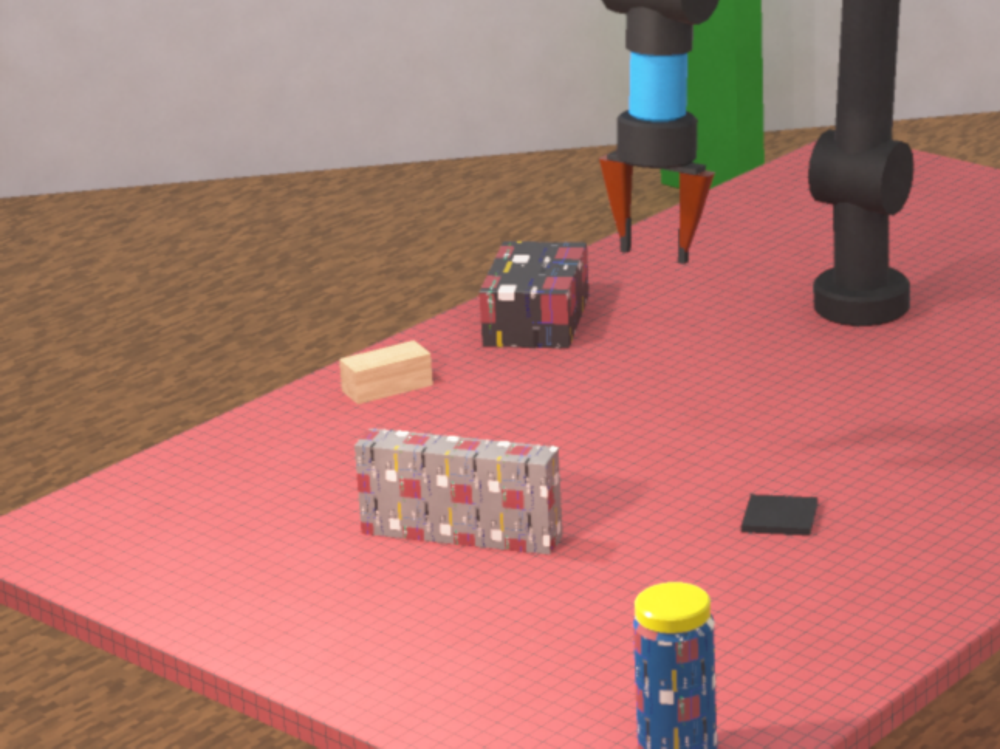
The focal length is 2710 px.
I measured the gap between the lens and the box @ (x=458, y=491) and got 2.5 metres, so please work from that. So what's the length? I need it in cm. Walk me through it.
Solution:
Depth ~ 250.0 cm (your figure)
Edges: (357, 481), (561, 501)
Span in the image = sqrt((561 - 357)**2 + (501 - 481)**2) = 205 px
Actual span = depth * span in the image / focal length = 250.0 * 205 / 2710 = 18.9 cm
